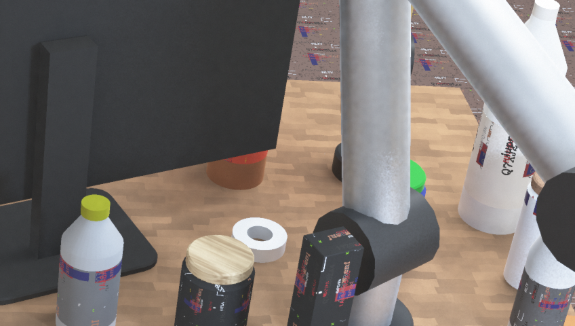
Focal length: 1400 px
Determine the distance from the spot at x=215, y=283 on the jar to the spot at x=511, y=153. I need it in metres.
0.47 m
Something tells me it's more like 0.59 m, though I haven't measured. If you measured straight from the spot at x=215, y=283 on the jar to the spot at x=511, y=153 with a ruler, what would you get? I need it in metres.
0.47 m
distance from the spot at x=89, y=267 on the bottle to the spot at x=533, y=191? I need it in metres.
0.54 m
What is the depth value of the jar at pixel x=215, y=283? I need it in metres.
1.47 m
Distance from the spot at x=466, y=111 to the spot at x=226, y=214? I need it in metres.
0.49 m
